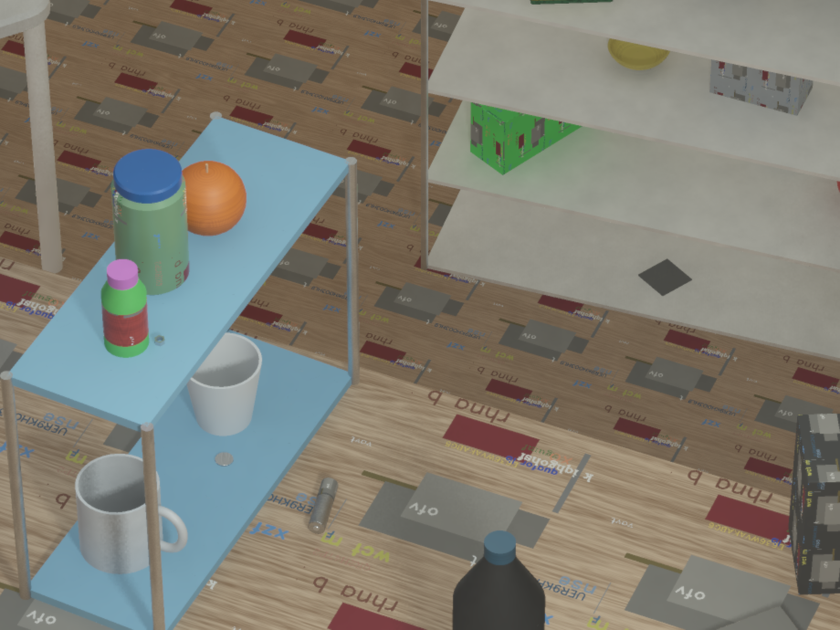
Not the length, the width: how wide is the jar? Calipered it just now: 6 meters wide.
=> Roughly 0.07 meters. The 6 meters figure must have the wrong number or unit.
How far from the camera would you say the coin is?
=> Somewhere near 4.71 meters.
